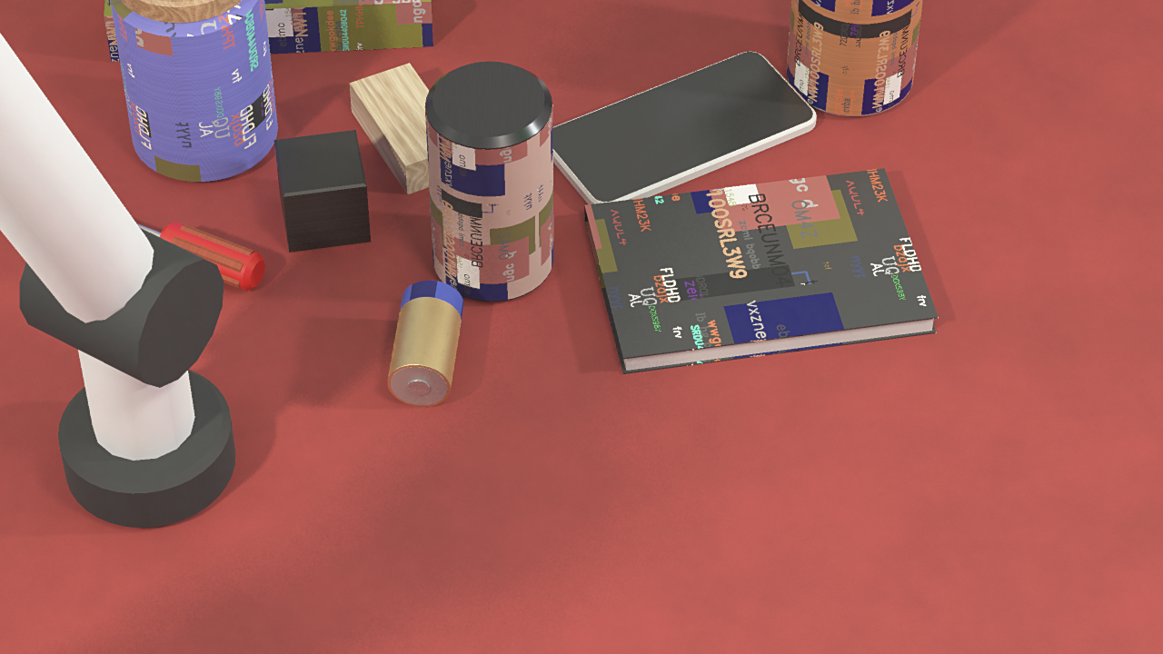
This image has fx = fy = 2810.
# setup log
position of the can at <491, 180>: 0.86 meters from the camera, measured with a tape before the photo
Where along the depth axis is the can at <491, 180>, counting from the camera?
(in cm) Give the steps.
Distance = 86.0 cm, as given
So the depth is 86.0 cm.
